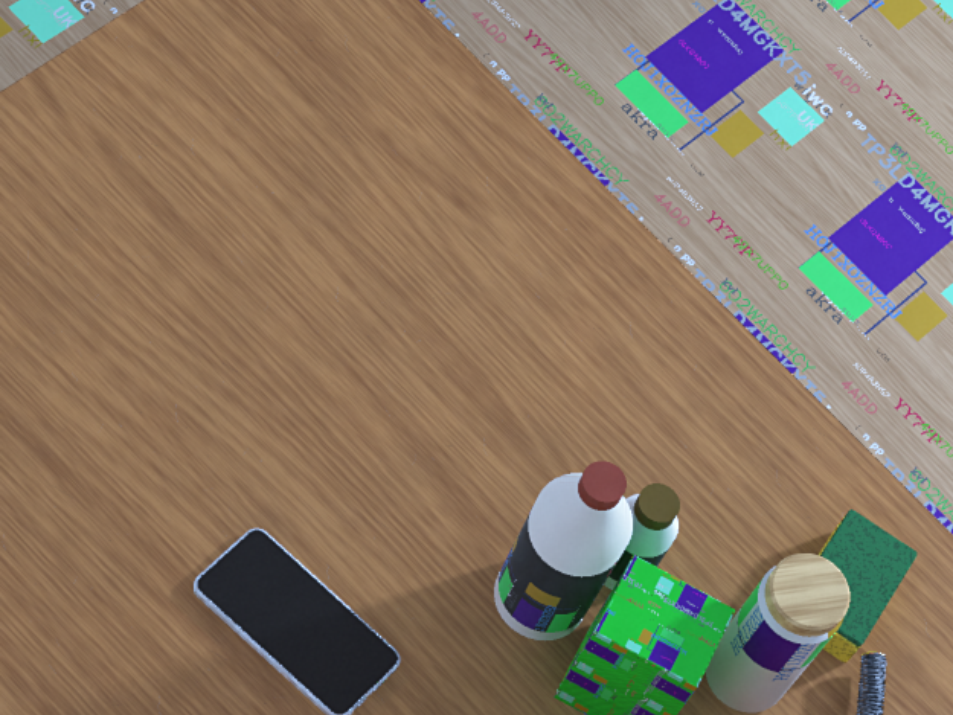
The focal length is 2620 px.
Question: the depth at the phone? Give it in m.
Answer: The camera is separated from the phone by 1.82 m.

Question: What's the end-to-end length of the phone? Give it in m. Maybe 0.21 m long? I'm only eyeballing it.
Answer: The true length of the phone, not its pixel size, is 0.14 m.

